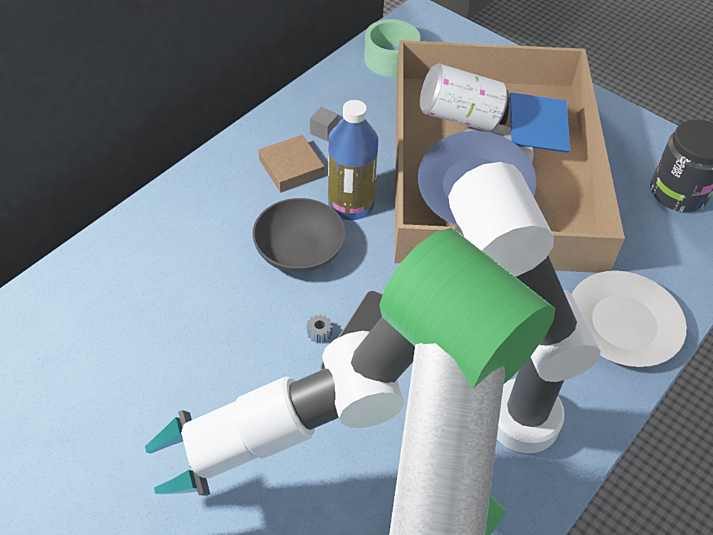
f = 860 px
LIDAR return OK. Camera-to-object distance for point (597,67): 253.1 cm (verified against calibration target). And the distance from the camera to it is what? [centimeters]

253.1 cm

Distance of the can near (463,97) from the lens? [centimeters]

118.7 cm

